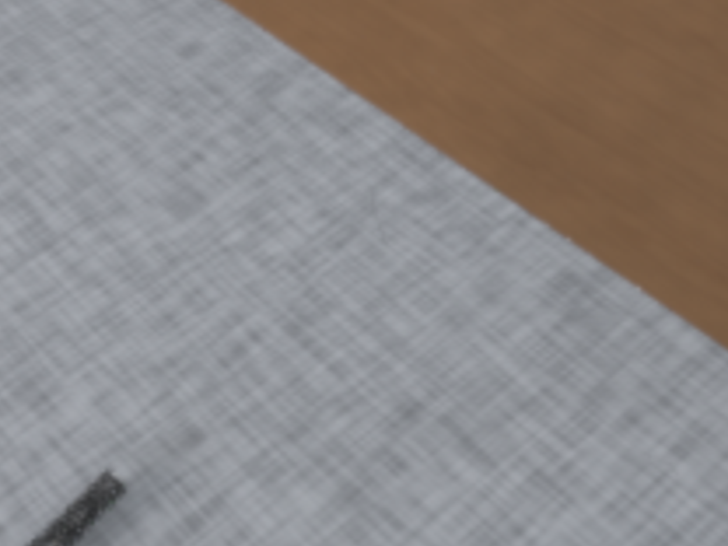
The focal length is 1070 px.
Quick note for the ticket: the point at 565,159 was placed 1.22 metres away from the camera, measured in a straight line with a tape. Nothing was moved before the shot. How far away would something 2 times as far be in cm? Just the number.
244
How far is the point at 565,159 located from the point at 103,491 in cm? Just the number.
108
